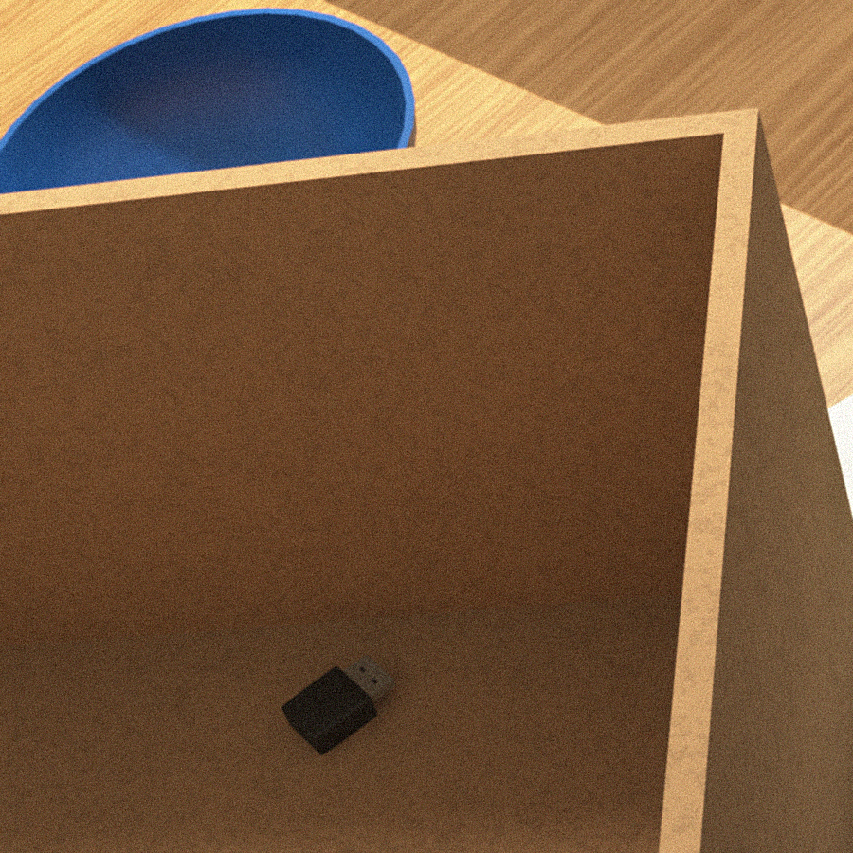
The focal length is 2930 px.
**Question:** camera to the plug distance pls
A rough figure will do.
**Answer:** 83 centimeters.

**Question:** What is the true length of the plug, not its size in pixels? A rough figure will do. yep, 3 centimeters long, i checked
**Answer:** 3 centimeters.

